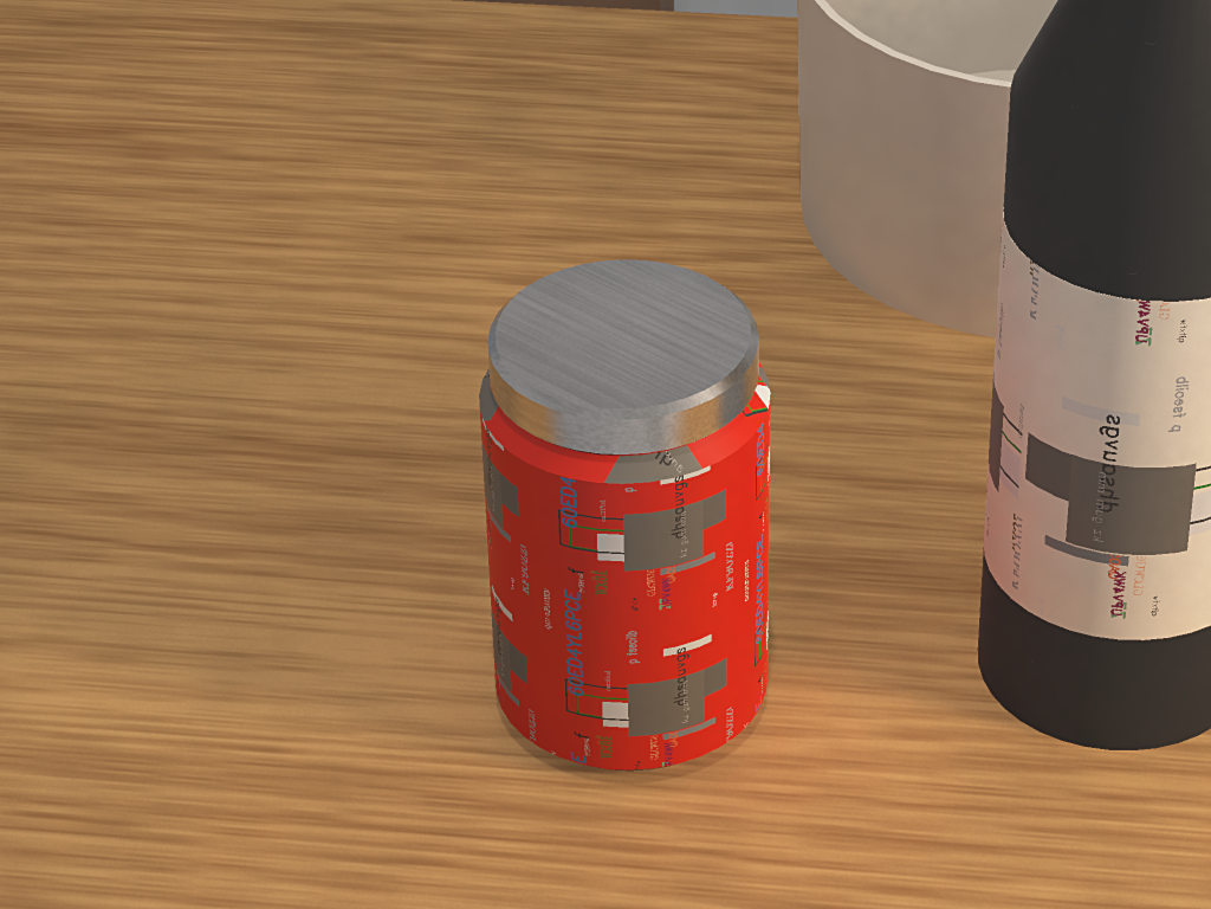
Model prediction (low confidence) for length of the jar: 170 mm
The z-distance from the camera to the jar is 861 mm.
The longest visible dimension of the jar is 138 mm.
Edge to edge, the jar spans 75 mm.
